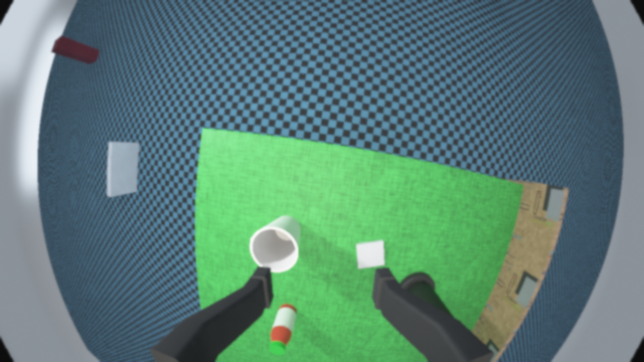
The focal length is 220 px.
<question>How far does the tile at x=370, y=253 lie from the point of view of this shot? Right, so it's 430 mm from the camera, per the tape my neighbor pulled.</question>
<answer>430 mm</answer>
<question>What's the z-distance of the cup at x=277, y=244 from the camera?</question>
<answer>409 mm</answer>
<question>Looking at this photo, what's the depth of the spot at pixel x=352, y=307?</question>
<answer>453 mm</answer>
